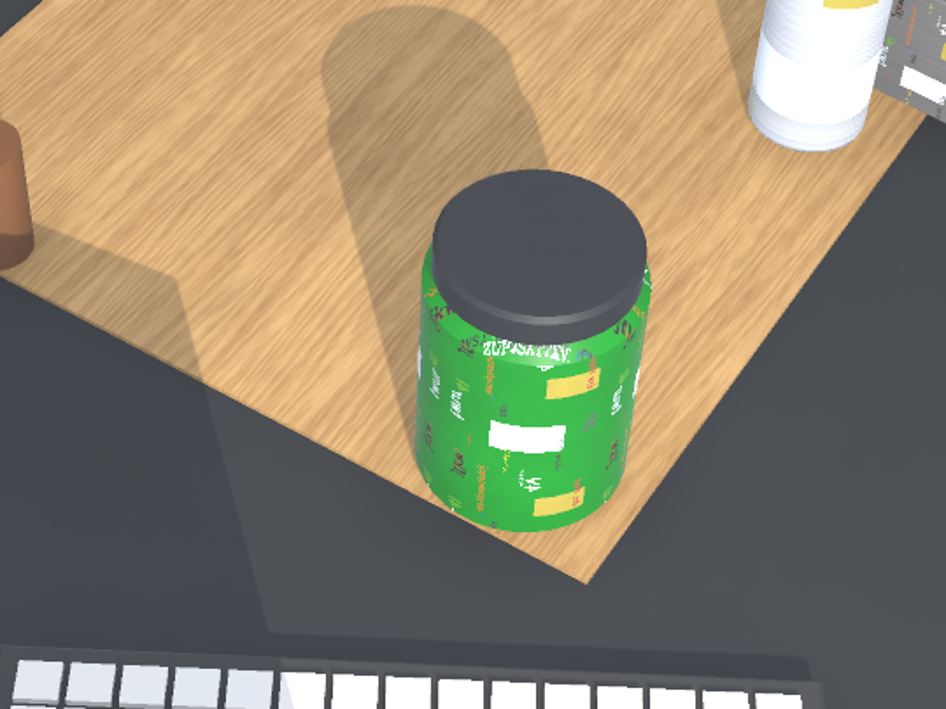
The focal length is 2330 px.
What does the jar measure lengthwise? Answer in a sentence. It's about 141mm long.
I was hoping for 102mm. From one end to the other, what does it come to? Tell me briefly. 141mm, roughly.
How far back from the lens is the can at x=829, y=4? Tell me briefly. Roughly 979mm.
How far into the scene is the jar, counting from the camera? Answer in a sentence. It's 821mm away.
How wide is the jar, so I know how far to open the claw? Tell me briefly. Probably around 81mm.
